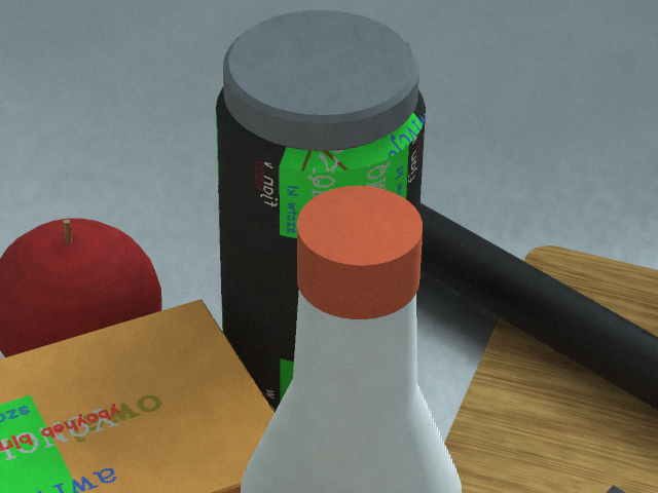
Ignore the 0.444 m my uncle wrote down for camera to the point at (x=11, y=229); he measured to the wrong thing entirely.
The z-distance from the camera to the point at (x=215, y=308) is 0.77 m.
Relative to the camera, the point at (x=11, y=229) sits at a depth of 0.807 m.
